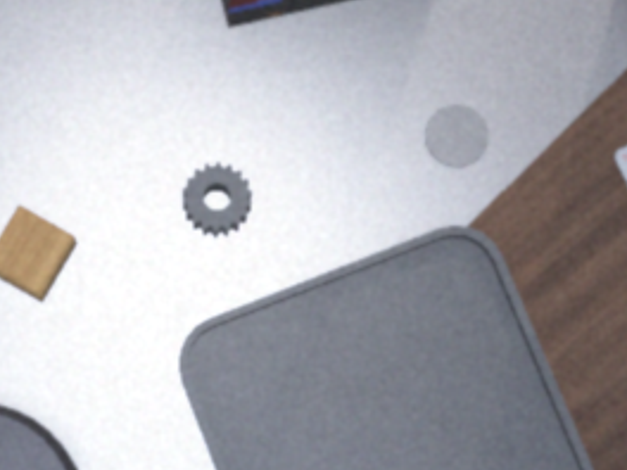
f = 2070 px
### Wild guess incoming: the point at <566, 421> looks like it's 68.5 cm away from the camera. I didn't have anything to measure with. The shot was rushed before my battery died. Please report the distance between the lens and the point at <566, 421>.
79.9 cm

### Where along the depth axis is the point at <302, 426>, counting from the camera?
80 cm

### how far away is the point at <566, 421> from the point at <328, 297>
10.2 cm

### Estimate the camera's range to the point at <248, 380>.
80.2 cm

